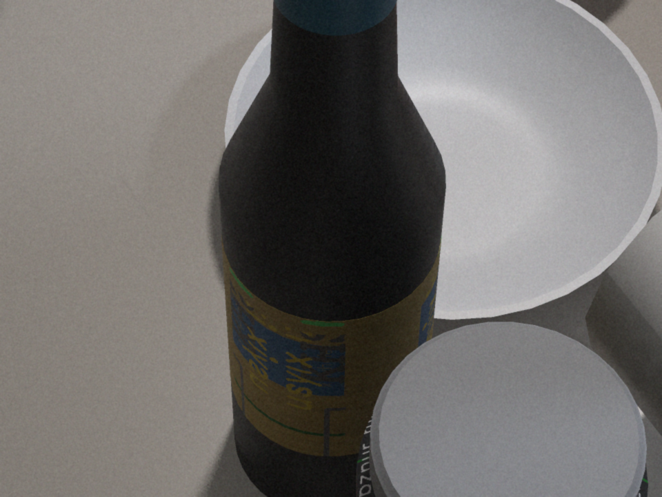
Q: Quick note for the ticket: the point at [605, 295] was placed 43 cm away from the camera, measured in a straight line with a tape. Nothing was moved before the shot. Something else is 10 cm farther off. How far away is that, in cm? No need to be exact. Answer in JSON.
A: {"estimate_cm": 53}
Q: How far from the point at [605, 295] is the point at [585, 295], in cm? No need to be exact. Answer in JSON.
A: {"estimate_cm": 10}
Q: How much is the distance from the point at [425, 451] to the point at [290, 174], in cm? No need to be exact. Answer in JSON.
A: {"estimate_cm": 6}
